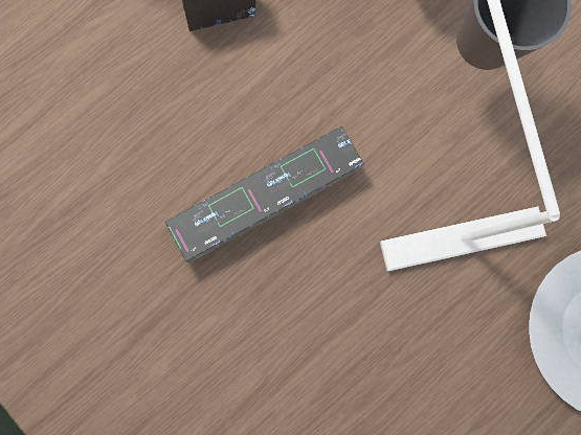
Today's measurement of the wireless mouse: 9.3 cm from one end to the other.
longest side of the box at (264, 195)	19.2 cm.
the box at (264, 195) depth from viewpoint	70.2 cm.
